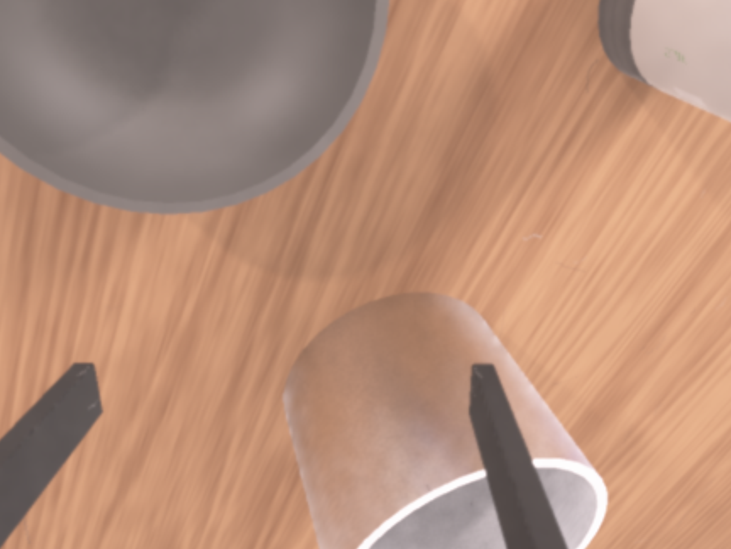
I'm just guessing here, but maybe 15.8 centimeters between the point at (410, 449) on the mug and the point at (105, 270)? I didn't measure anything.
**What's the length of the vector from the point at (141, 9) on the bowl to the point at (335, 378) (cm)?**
12.2

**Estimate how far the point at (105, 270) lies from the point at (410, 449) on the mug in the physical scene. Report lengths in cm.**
10.3

